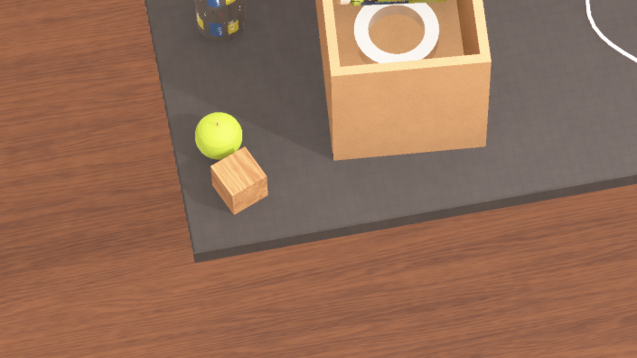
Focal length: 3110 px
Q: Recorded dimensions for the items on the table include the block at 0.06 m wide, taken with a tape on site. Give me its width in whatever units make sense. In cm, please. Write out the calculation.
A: Real span = 6.0 cm (as stated)
There's nothing to calculate: the width is 6.0 cm.
